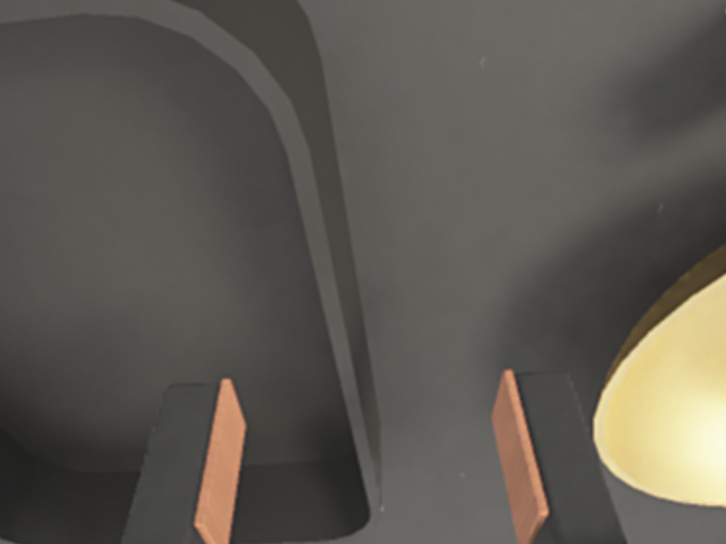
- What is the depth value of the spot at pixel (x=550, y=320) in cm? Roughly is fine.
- Approx. 20 centimetres.
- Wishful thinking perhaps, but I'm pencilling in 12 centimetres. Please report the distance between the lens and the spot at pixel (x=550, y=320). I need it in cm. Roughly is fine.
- Approx. 20 centimetres.
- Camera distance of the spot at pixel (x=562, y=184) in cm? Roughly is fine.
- Approx. 16 centimetres.
